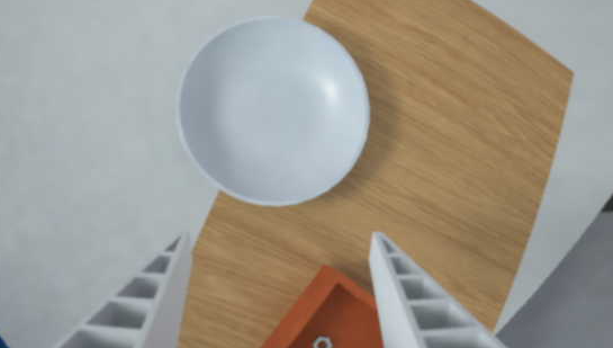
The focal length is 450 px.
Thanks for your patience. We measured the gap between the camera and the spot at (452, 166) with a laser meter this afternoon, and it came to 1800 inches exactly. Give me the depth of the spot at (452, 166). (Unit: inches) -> About 14.4 inches, going by the photo. Is 1800 inches a typo?
